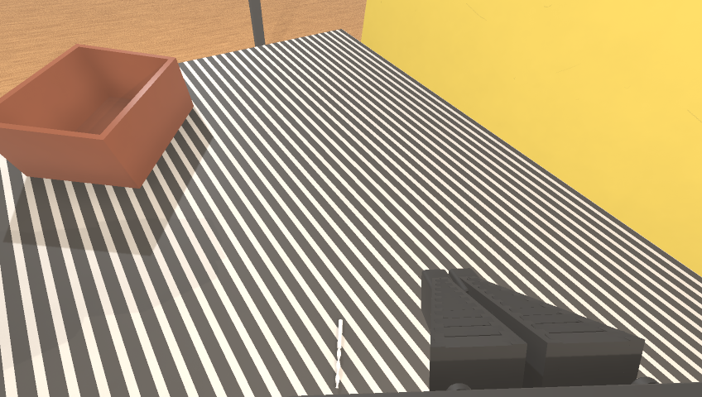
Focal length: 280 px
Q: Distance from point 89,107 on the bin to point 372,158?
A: 41.3 cm
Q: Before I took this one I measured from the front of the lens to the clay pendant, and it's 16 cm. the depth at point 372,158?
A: 42.8 cm
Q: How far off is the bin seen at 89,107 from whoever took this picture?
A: 40.4 cm
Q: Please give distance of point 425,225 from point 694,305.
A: 33.4 cm
